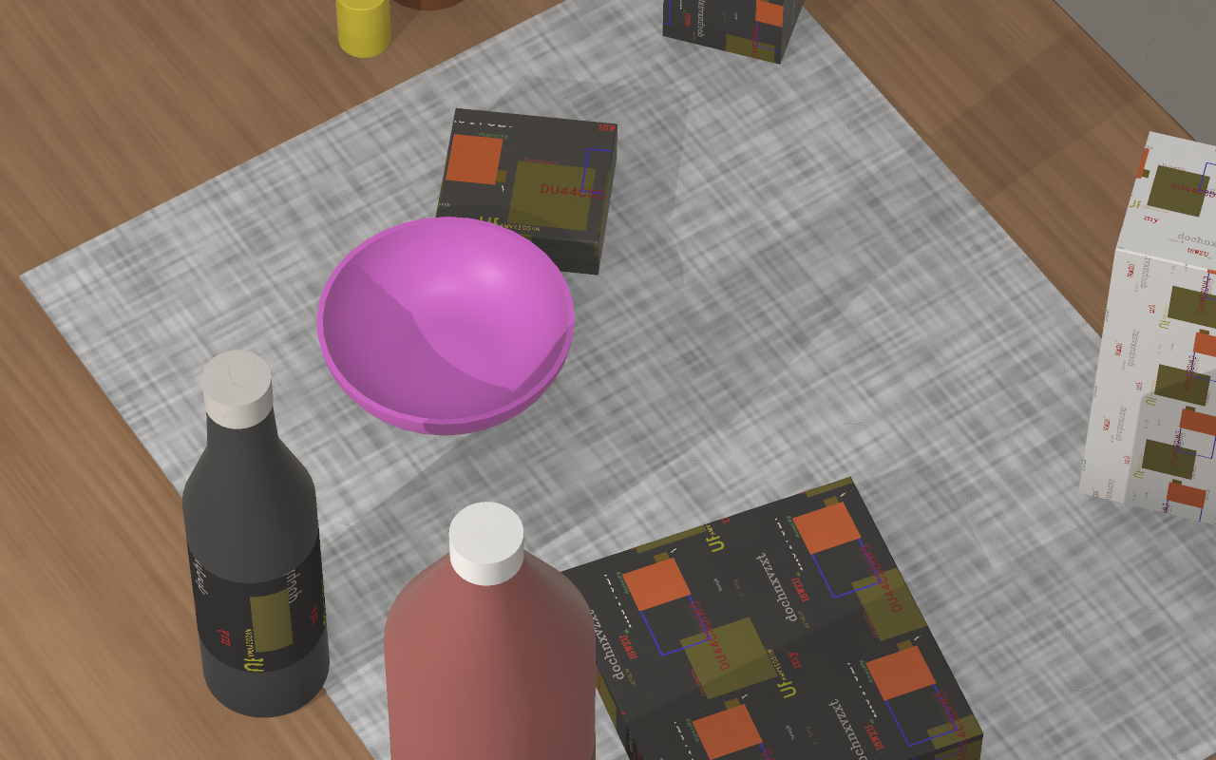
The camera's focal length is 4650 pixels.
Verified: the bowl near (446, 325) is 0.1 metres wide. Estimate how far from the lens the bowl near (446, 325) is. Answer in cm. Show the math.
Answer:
Real size ≈ 10.0 cm (your figure)
Opposite edges: (317, 334), (574, 317)
Size in pixels = √((574 − 317)² + (334 − 317)²) = 258 px
Distance from the camera = focal length × real size / size in pixels = 4650 × 10.0 / 258 = 180.2 cm
